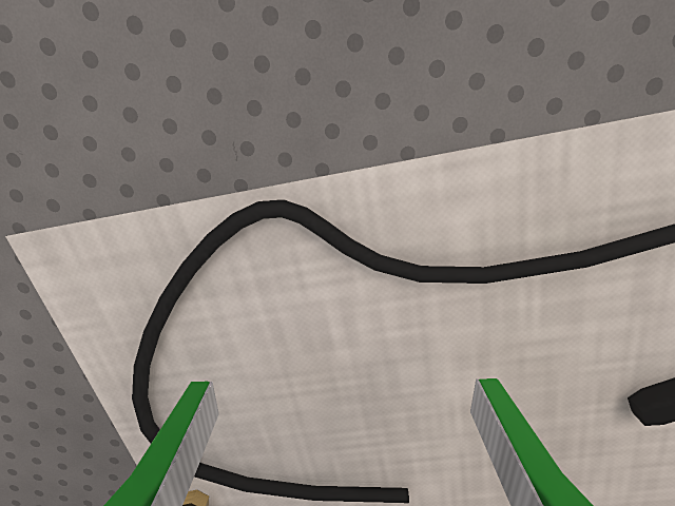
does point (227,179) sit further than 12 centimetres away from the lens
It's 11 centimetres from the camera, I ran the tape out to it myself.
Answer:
No.
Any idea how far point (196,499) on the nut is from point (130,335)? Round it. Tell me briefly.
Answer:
Straight line: 9 centimetres.
